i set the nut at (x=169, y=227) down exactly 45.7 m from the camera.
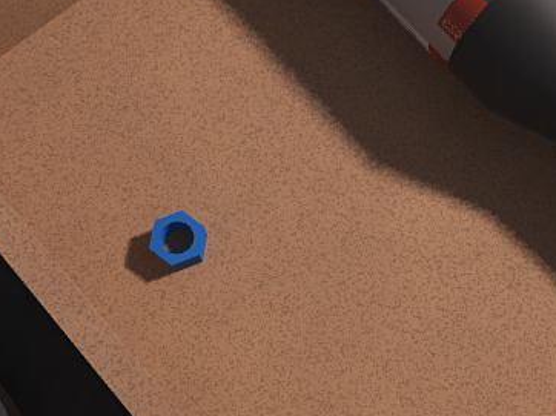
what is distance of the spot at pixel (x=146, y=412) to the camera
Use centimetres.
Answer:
roughly 36.8cm
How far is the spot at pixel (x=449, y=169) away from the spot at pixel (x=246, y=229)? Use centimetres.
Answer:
roughly 8.4cm
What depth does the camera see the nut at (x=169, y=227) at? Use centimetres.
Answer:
About 45.7cm, going by the photo. Is 45.7 m a typo?
